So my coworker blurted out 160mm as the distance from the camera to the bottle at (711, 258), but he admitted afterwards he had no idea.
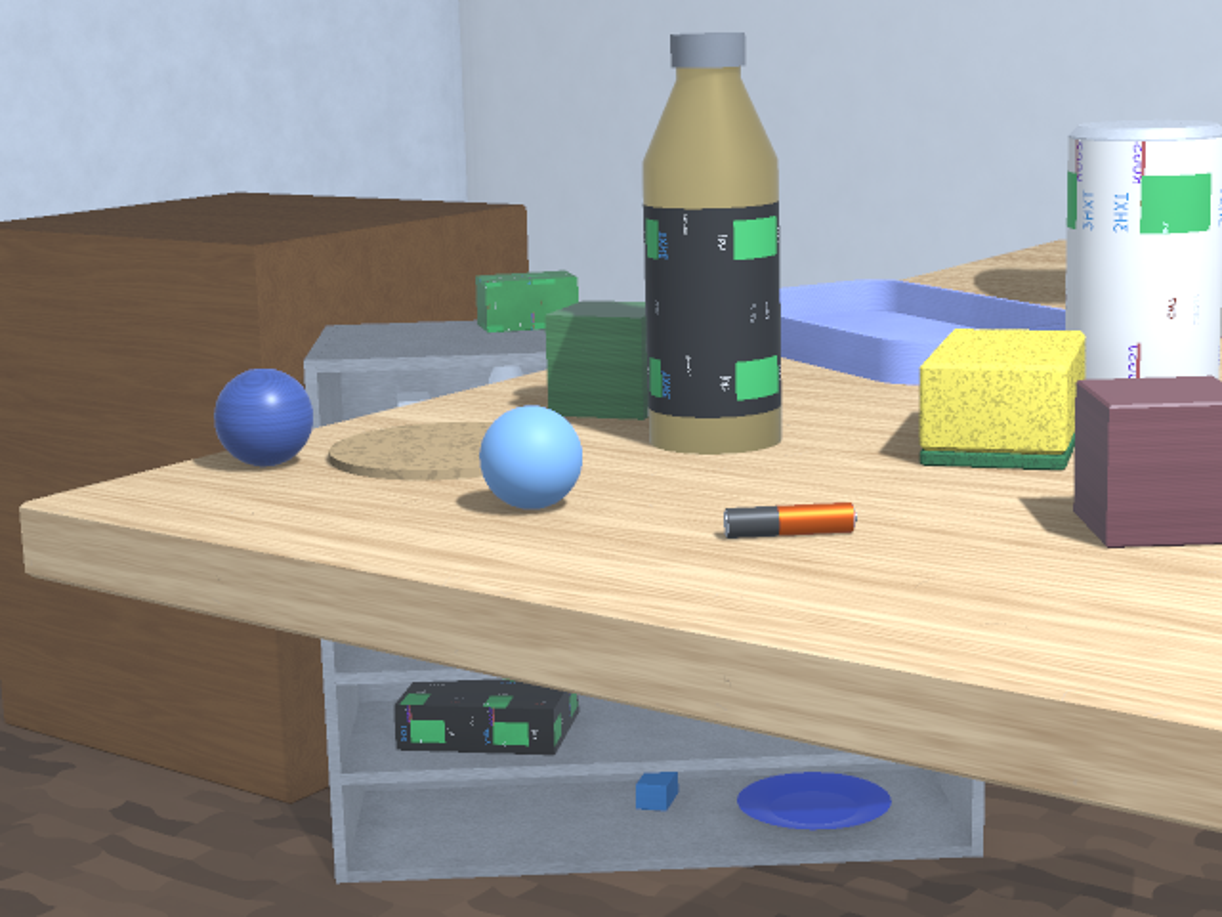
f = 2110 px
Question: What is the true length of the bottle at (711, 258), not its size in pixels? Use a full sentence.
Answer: The longest visible dimension of the bottle at (711, 258) is 167mm.

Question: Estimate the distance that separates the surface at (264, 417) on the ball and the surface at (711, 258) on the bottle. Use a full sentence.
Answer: The Euclidean distance from the surface at (264, 417) on the ball to the surface at (711, 258) on the bottle measures 188mm.

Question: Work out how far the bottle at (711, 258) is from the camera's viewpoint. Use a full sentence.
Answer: In camera coordinates, the bottle at (711, 258) has a depth of 837mm.

